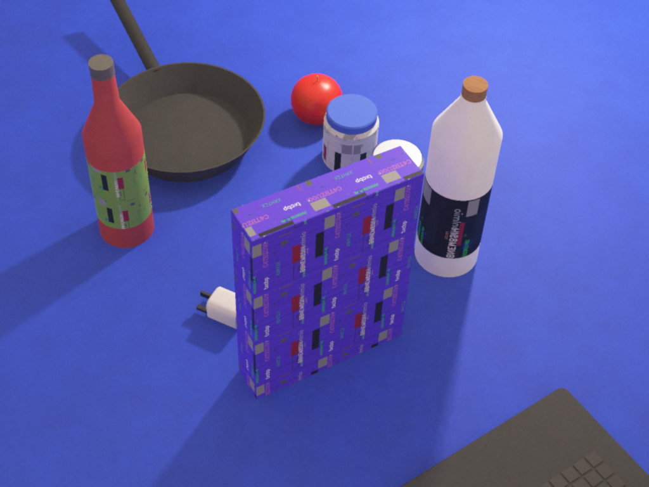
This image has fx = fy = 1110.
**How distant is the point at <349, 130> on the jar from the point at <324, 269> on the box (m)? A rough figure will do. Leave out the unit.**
0.4

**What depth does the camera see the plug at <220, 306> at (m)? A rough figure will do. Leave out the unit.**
1.4

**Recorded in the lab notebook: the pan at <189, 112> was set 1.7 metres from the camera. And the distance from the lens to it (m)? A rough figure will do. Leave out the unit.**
1.7

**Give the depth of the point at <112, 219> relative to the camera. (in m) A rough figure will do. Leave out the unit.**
1.5

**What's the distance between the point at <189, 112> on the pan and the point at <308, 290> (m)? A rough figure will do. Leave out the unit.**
0.5

